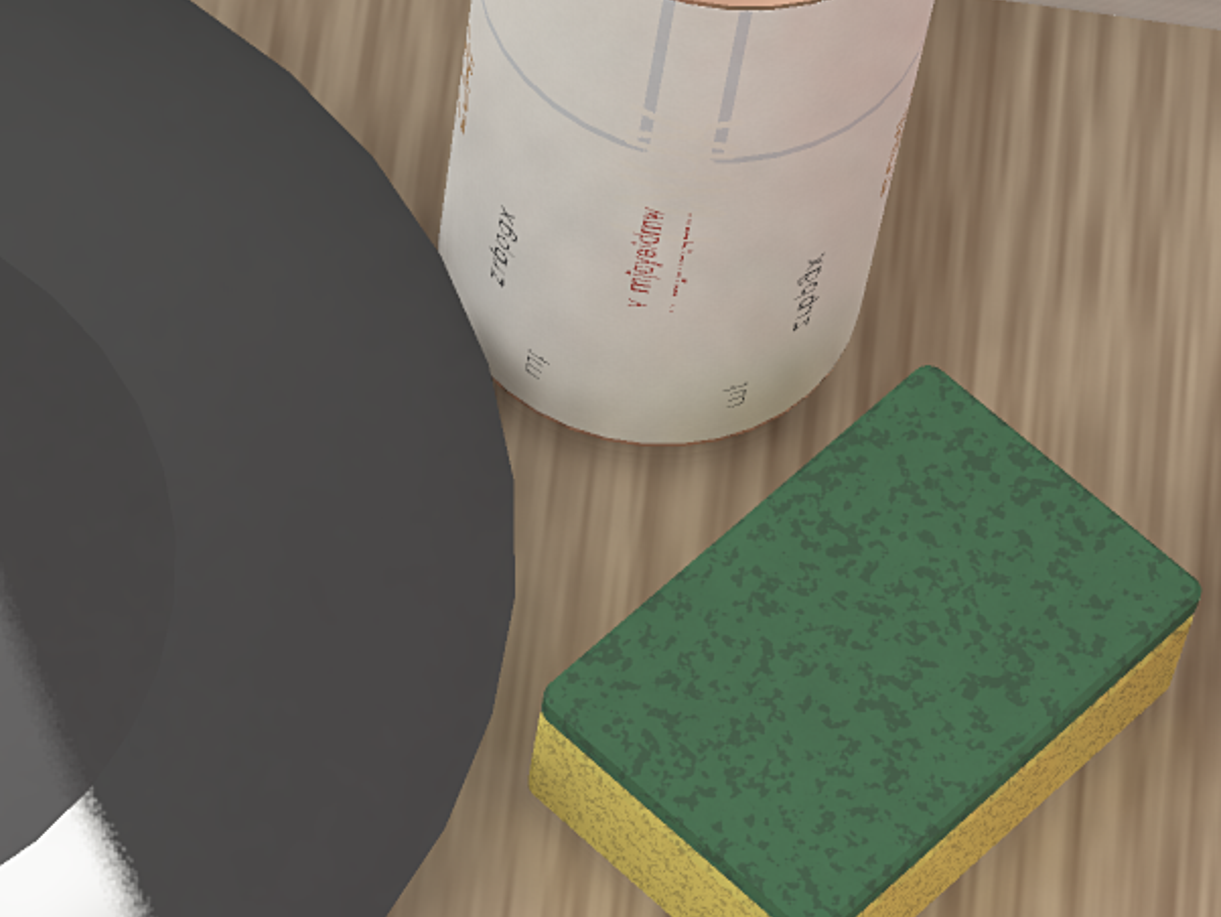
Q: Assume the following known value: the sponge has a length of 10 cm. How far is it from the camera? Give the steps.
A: True size ≈ 10.0 cm, as given
Edges: (638, 885), (1080, 485)
Apparent size = √((1080 - 638)² + (885 - 485)²) = 596 px
Focal length ≈ 6470 px
Distance from the camera = focal length · true size / apparent size = 6470 · 10.0 / 596 = 108.6 cm
